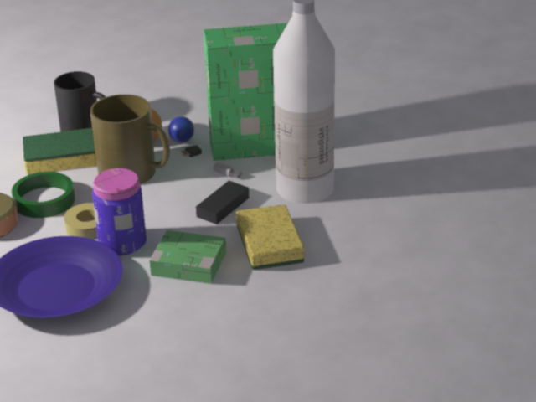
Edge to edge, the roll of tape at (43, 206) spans 0.09 metres.
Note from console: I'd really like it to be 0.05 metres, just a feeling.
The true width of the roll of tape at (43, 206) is 0.09 metres.
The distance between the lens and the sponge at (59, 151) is 1.89 metres.
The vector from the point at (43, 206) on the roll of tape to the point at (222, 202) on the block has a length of 0.26 metres.
